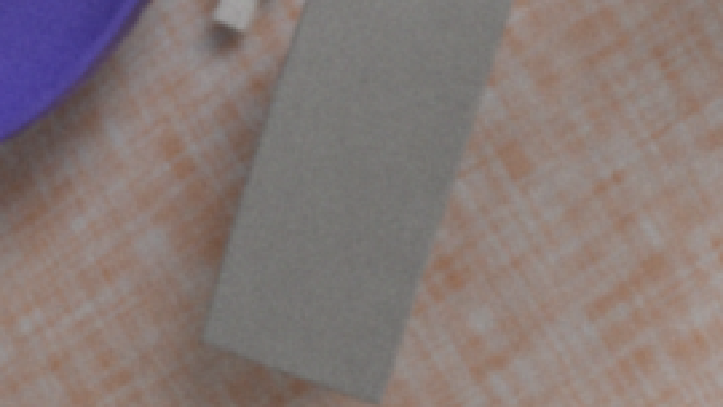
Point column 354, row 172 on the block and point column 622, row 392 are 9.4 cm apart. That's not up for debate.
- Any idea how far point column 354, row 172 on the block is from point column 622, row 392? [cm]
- 9.4 cm
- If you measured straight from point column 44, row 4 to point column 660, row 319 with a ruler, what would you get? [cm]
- 18.3 cm
